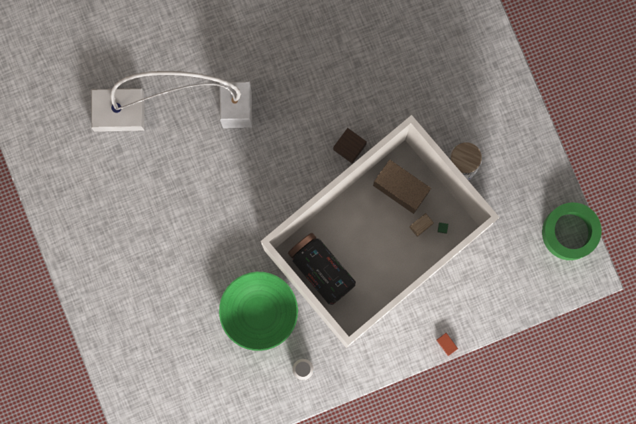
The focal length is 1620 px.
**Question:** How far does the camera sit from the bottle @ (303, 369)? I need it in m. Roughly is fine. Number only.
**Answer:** 3.2

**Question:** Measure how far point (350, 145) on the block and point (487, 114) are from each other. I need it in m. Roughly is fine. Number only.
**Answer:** 0.3

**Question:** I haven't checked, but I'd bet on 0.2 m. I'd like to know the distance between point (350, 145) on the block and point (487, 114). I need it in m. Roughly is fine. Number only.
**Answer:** 0.3

